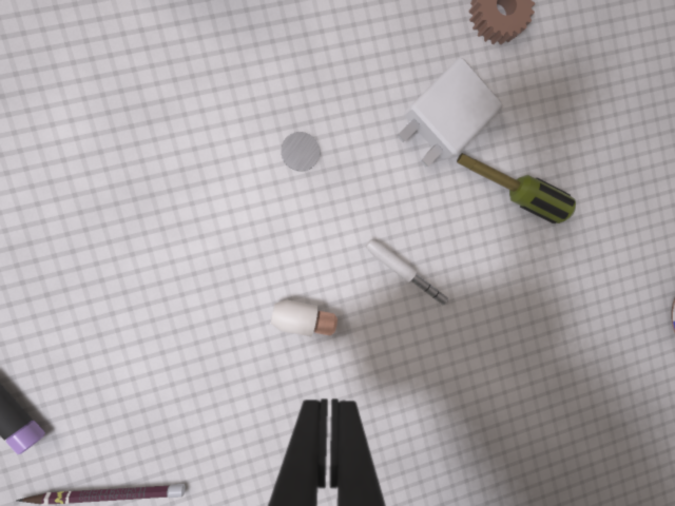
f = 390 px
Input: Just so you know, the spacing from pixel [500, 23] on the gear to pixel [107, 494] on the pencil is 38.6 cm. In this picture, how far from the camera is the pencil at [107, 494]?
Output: roughly 24.1 cm
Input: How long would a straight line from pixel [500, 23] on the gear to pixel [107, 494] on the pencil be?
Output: 38.6 cm
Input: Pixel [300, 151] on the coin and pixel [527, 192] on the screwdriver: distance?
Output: roughly 14.9 cm
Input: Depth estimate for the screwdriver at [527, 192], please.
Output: roughly 25.4 cm
